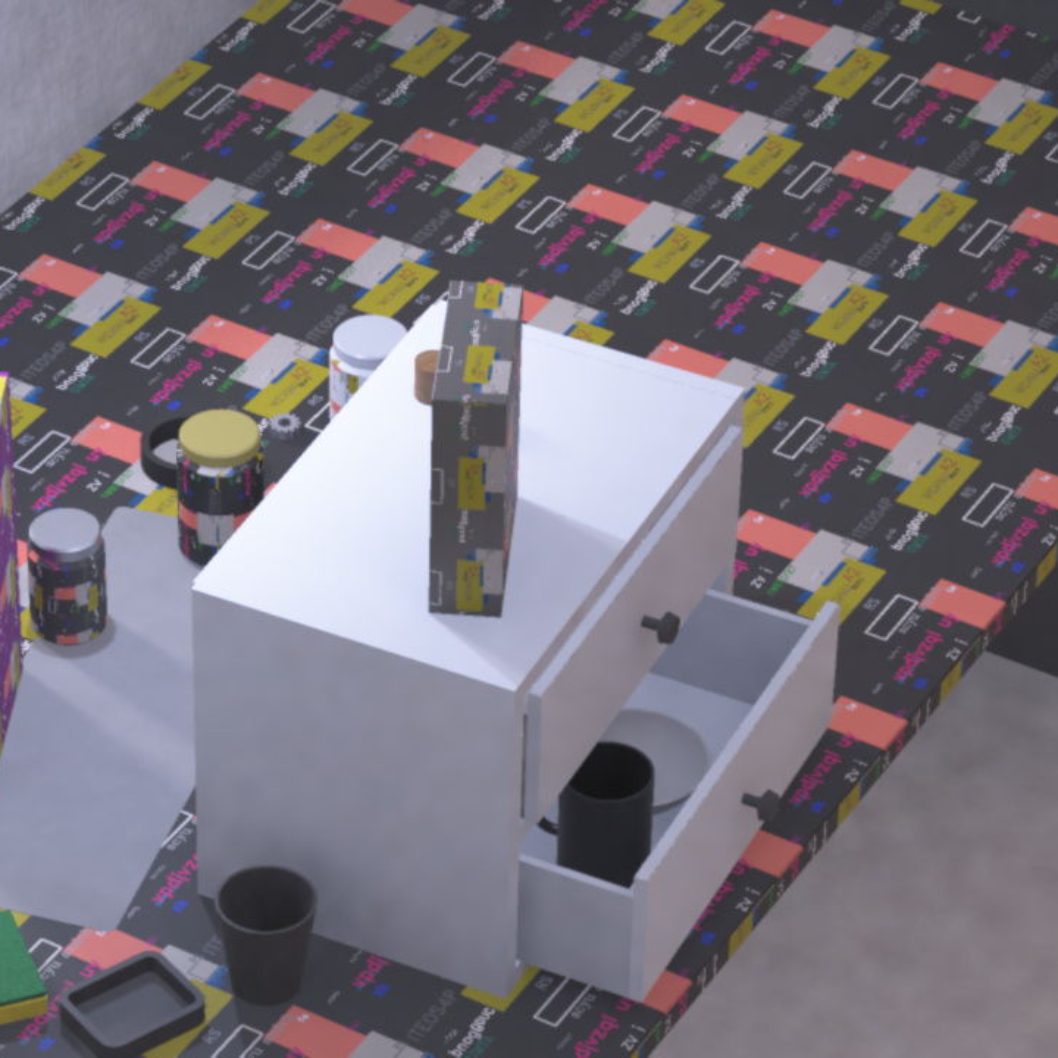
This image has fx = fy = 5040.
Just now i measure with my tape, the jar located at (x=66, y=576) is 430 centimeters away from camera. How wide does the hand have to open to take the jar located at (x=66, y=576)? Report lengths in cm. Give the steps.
Depth: about 430.0 cm (your figure)
Edges: (27, 578), (104, 575)
Apparent span = sqrt((104 - 27)^2 + (578 - 575)^2) = 77 px
Physical span = depth * apparent span / focal length = 430.0 * 77 / 5040 = 6.6 cm
